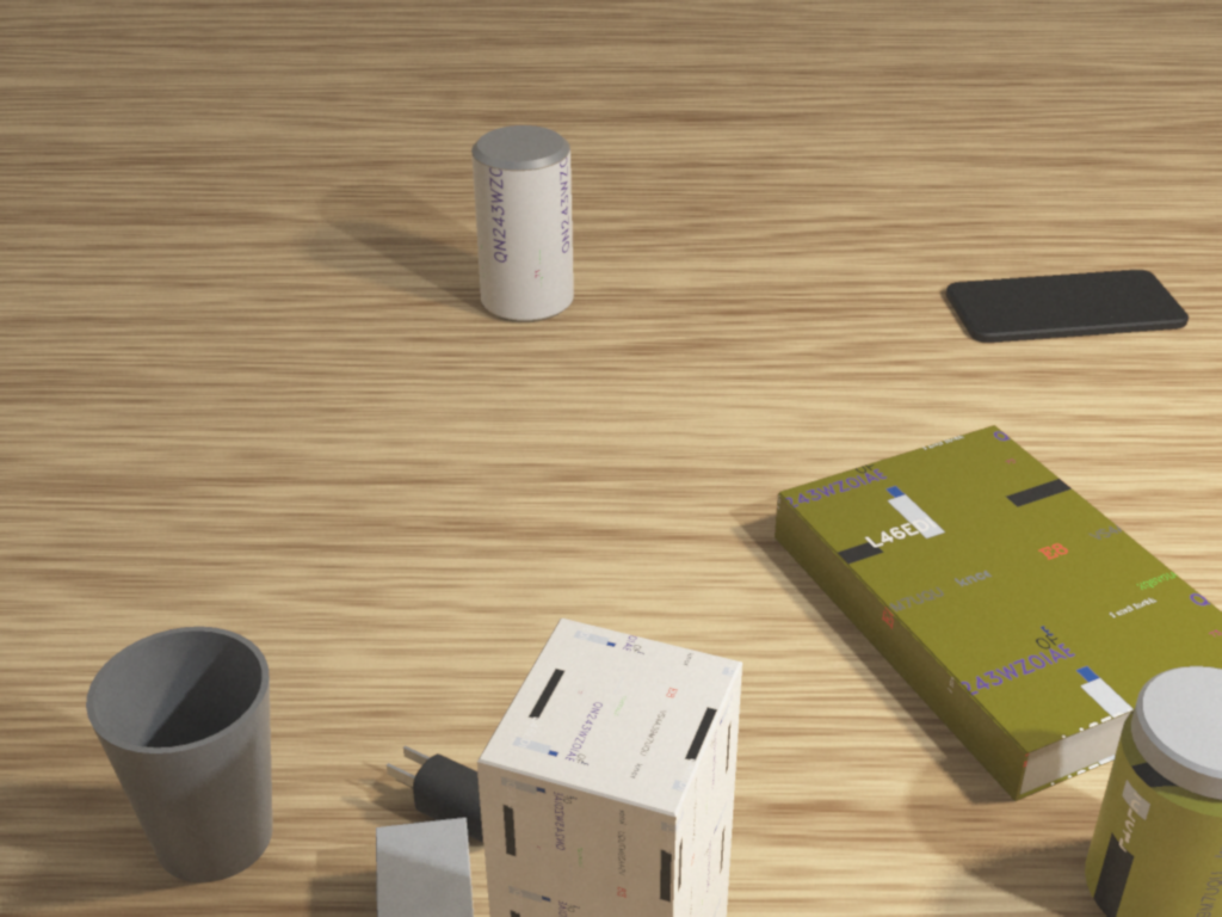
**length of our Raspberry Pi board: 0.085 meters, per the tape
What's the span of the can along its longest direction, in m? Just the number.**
0.133

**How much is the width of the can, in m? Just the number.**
0.064

